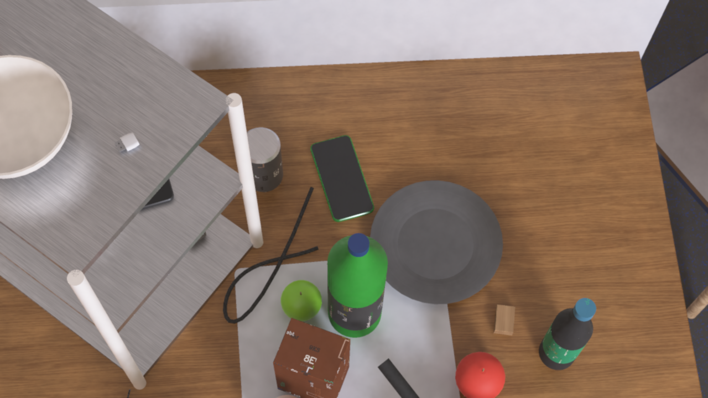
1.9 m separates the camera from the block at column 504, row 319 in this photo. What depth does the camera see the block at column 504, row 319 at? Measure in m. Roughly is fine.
1.9 m
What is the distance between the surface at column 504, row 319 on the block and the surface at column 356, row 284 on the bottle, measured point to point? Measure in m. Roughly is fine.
0.3 m
